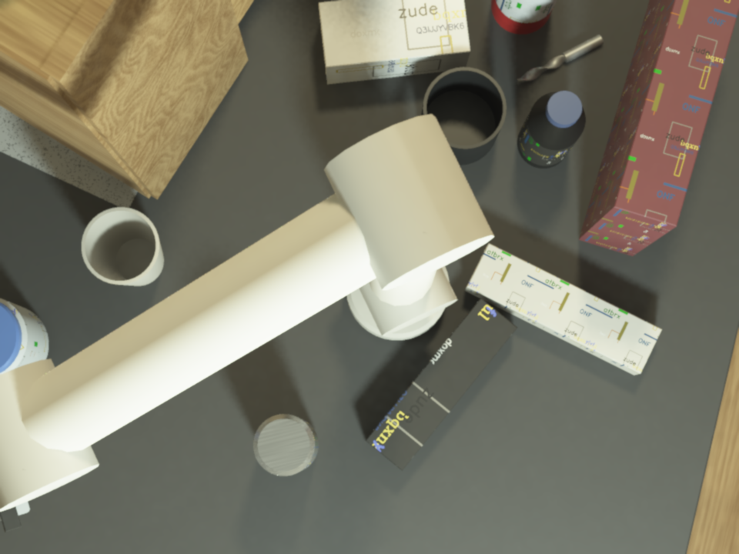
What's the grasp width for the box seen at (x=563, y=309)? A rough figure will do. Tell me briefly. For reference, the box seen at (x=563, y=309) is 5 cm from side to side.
It's 5 cm.
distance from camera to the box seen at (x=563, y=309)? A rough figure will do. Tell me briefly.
It's 140 cm away.
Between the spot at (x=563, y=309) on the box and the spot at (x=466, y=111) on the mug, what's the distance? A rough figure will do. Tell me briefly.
22 cm
